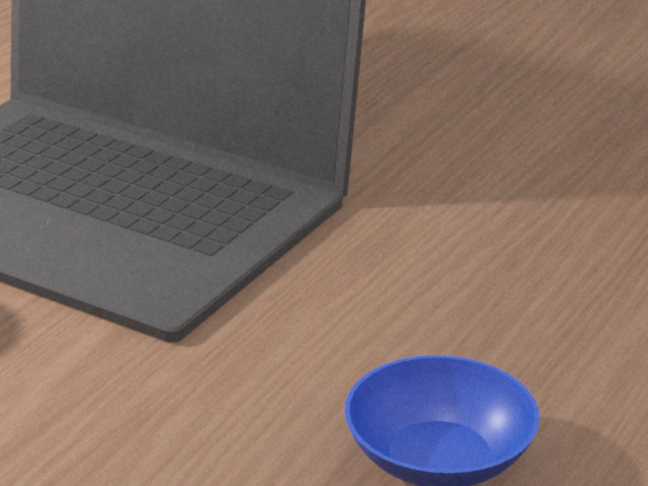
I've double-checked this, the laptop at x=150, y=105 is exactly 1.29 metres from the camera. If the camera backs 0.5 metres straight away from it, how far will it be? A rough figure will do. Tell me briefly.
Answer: Going by the figure you gave, it's 1.79 metres.
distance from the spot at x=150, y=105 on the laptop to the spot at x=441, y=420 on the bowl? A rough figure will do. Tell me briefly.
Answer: I get 0.43 metres.
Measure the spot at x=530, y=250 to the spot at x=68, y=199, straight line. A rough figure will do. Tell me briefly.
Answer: 0.35 metres
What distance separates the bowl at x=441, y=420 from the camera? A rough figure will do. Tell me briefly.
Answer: Depth: 0.99 metres.
